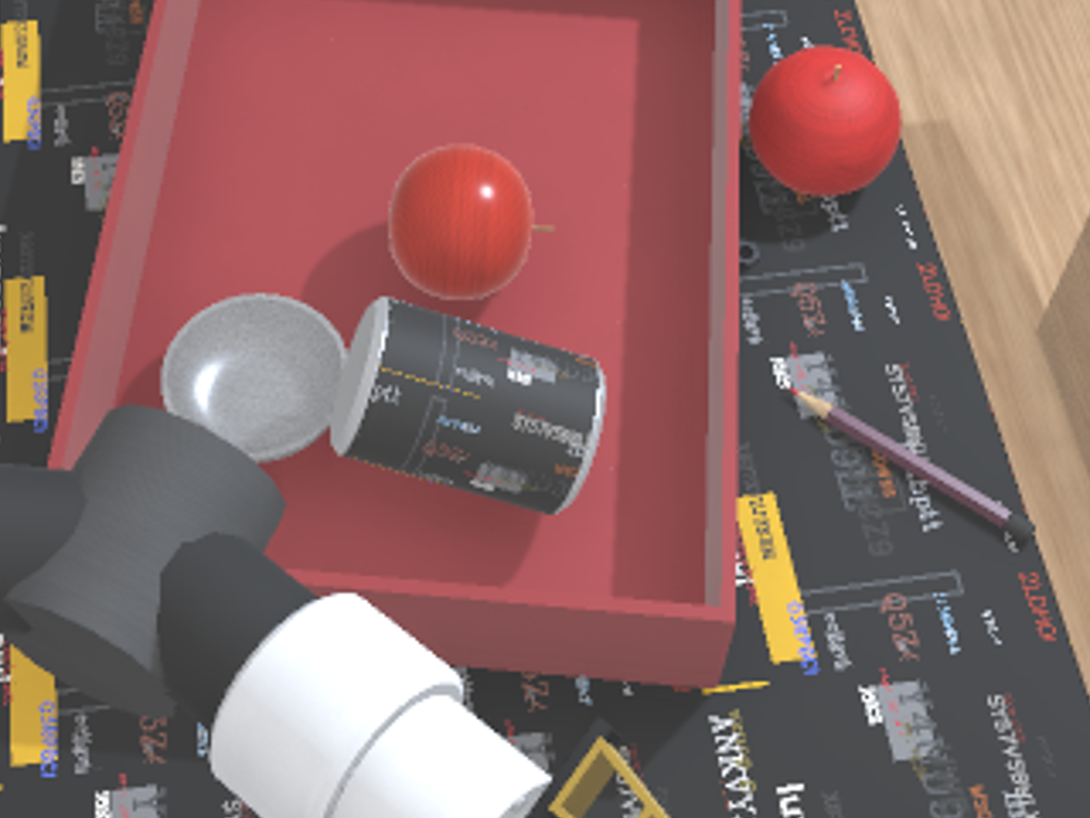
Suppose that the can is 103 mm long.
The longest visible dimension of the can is 103 mm.
